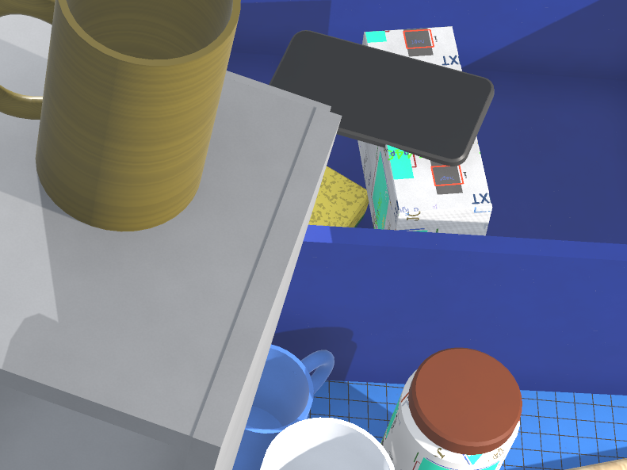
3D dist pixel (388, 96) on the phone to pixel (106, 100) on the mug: 67.6 centimetres
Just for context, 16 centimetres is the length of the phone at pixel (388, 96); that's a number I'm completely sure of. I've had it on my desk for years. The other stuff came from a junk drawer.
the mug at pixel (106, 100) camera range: 86.2 centimetres
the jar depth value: 141 centimetres
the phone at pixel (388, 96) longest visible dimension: 16 centimetres
